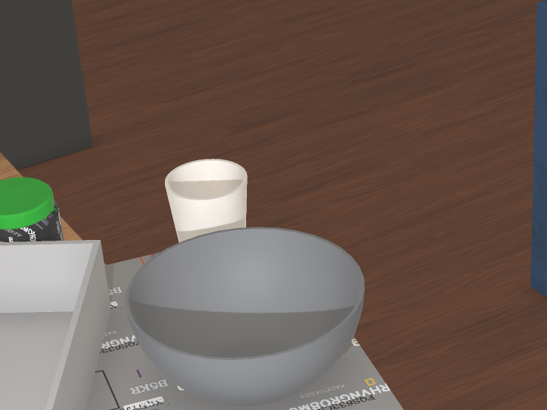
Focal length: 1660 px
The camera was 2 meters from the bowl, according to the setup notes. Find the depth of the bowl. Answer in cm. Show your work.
Depth ≈ 200.0 cm, as given
So the depth is 200.0 cm.
